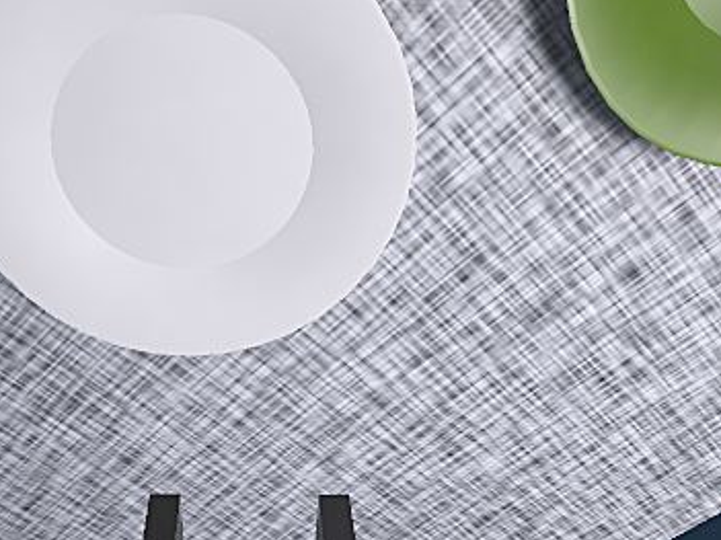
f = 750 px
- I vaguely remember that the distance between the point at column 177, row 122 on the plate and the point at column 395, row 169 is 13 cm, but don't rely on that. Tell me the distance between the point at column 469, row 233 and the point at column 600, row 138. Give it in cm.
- 7.3 centimetres.
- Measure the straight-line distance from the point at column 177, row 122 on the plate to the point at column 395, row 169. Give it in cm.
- 10.2 centimetres.
